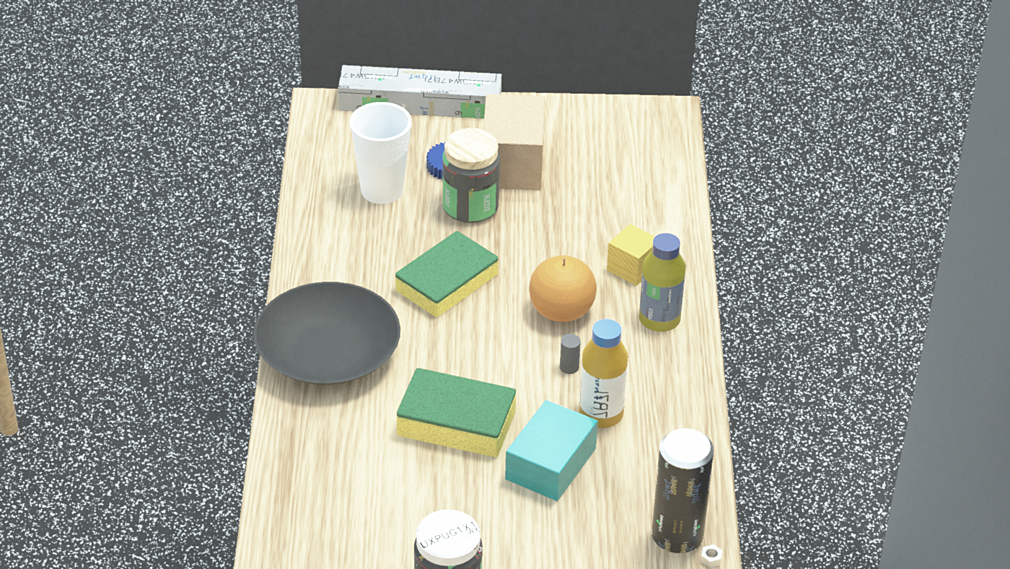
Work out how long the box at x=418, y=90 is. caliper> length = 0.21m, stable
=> 0.21m
